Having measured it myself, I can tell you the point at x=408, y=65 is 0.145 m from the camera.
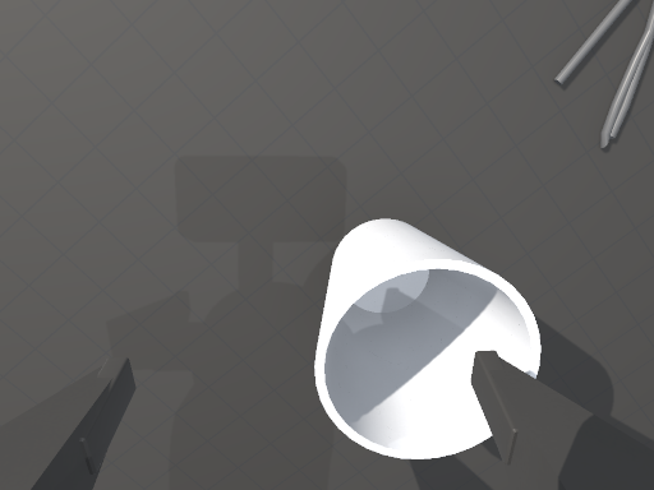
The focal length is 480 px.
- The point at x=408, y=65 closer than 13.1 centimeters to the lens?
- No.
